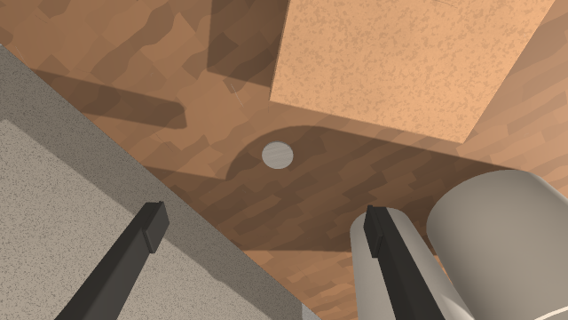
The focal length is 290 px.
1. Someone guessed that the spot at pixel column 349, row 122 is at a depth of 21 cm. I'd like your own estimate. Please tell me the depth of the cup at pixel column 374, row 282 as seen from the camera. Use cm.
16.4
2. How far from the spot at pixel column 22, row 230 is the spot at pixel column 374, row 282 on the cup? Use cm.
45.5
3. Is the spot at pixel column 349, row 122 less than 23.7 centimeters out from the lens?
yep
